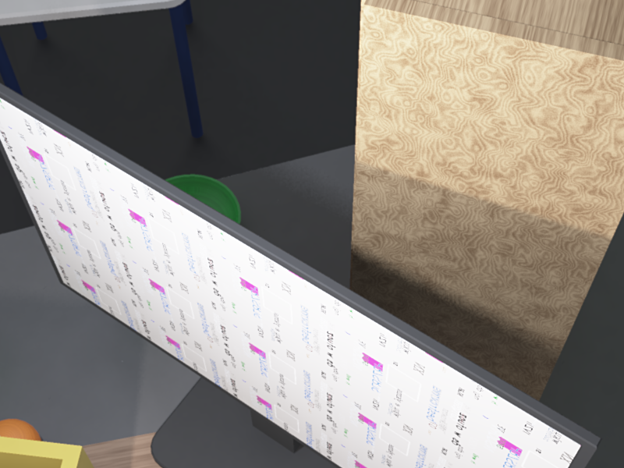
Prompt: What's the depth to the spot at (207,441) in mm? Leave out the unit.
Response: 1064

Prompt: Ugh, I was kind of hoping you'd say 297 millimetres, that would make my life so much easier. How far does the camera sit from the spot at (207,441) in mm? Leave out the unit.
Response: 1064

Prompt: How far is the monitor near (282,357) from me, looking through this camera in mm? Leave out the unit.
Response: 834

